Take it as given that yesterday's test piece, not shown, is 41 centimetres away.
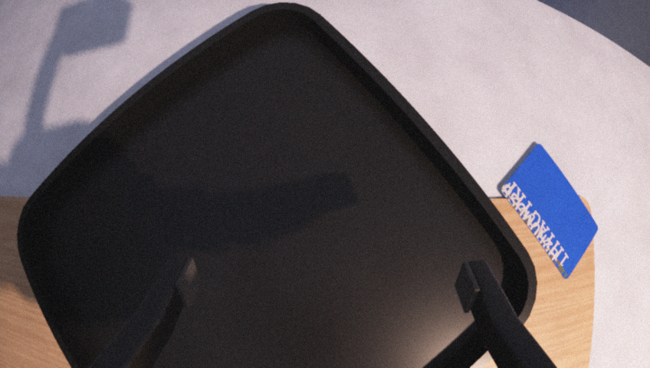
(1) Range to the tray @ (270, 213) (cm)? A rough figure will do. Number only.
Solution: 18
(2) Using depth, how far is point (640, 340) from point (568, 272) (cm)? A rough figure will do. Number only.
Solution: 14
